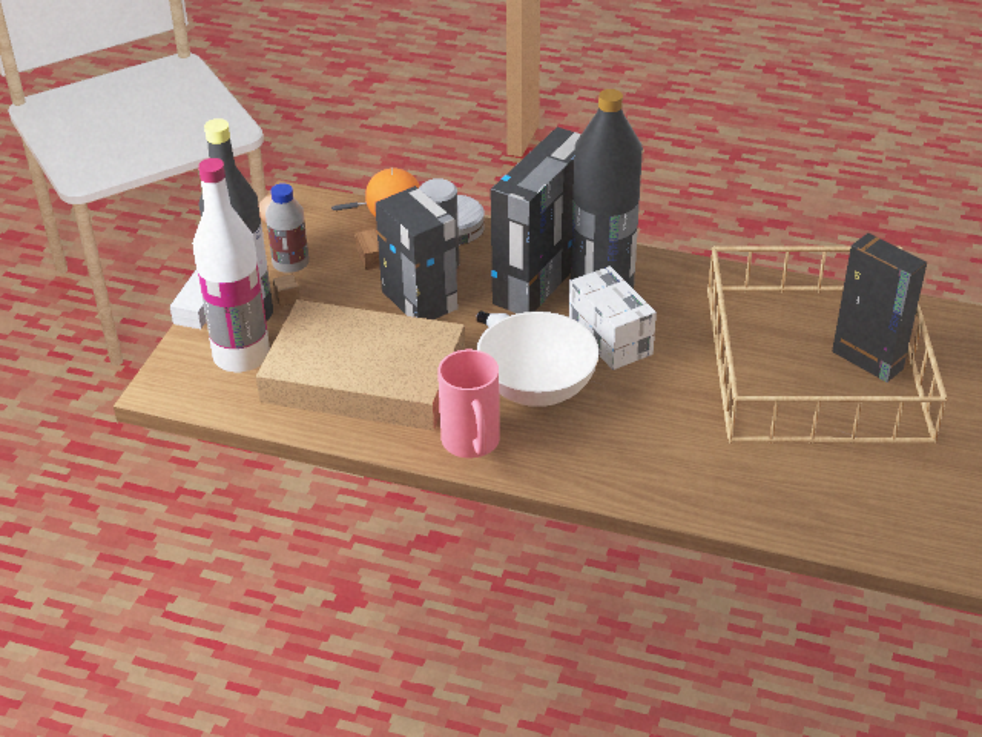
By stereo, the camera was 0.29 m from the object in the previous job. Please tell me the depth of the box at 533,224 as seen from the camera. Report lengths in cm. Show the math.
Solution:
Actual span ≈ 22.7 cm
Opposite edges: (524, 313), (537, 144)
Span in pixels = √((537 − 524)² + (313 − 144)²) = 169 px
Focal length ≈ 1530 px
Depth = focal length × actual span / span in pixels = 1530 × 22.7 / 169 = 205.5 cm
